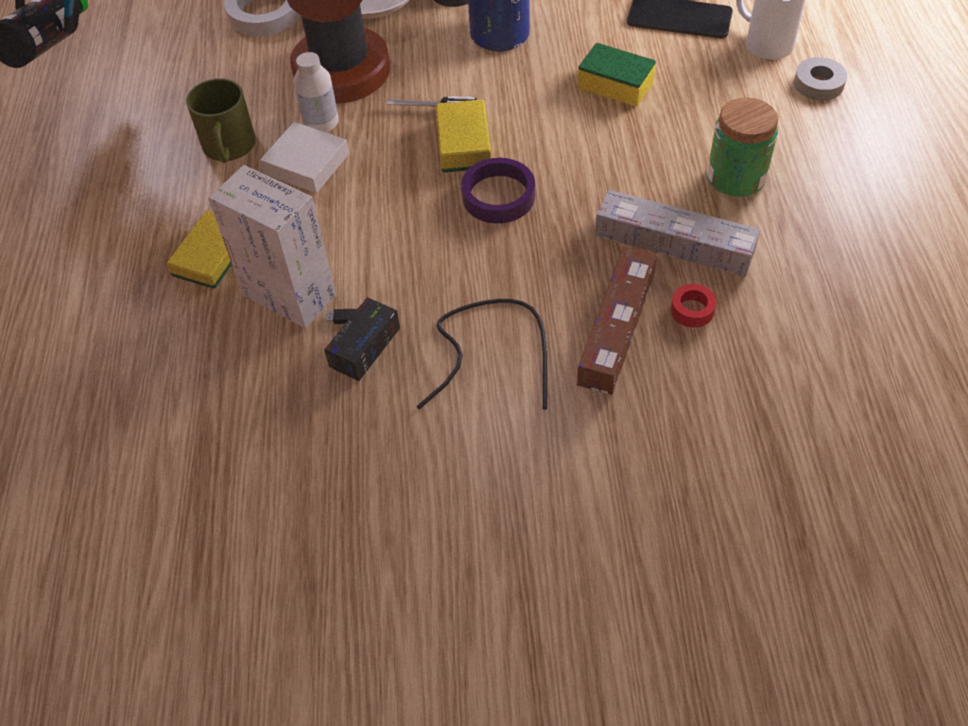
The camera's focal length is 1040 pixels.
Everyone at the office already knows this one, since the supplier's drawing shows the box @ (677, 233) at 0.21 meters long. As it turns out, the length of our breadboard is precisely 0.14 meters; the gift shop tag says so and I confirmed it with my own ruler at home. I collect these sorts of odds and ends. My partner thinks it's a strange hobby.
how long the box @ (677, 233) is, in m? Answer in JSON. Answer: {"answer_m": 0.21}
